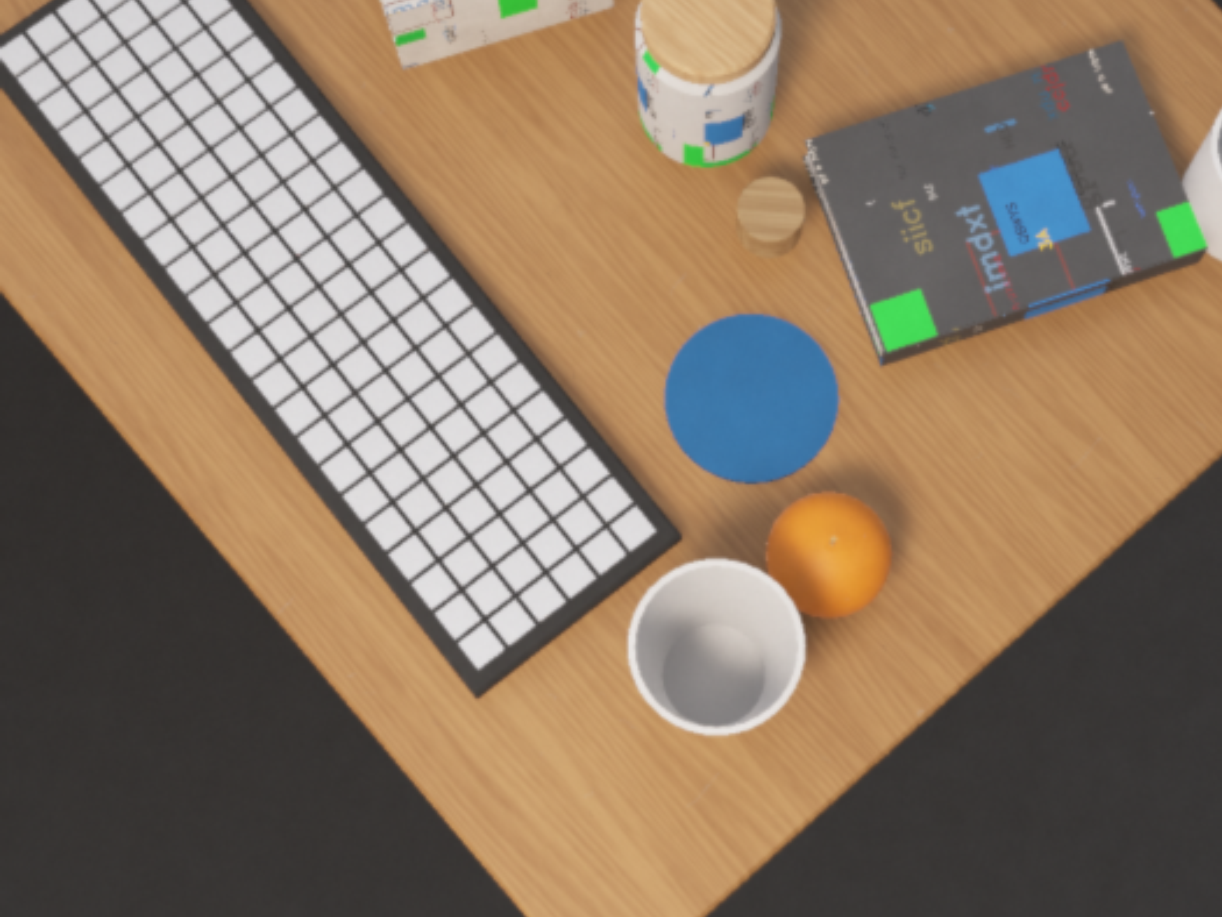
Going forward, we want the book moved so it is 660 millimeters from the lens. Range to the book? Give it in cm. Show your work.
True size ≈ 18.0 cm
Opposite edges: (839, 254), (1164, 148)
Size in the image = √((1164 - 839)² + (254 - 148)²) = 342 px
Focal length ≈ 2400 px
Depth = focal length × true size / size in the image = 2400 × 18.0 / 342 = 126.3 cm
